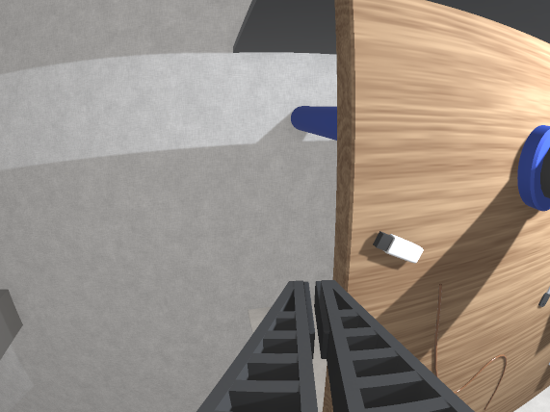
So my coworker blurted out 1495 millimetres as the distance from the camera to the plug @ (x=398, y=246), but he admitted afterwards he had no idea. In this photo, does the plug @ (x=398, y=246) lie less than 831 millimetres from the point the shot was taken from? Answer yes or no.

Yes

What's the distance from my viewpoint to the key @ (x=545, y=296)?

334 millimetres from the camera.

